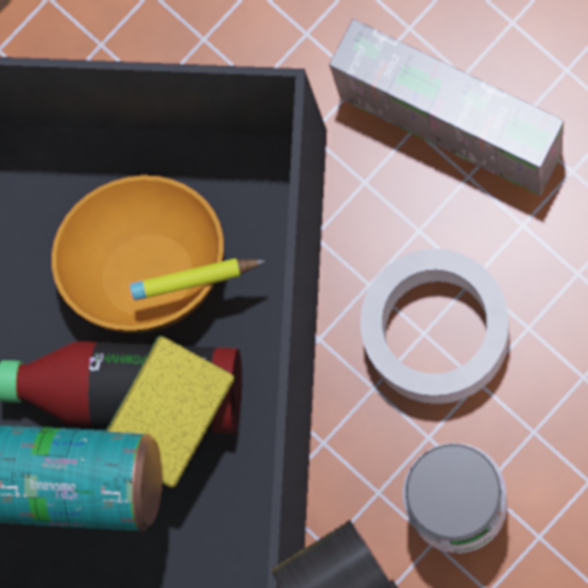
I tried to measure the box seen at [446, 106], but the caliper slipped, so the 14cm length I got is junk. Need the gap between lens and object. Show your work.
Actual size ≈ 17.4 cm
Edge pixels: (335, 52), (556, 160)
Size in the image = sqrt((556 - 335)^2 + (160 - 52)^2) = 246 px
Focal length ≈ 2360 px
Distance from the camera = focal length * actual size / size in the image = 2360 * 17.4 / 246 = 166.9 cm
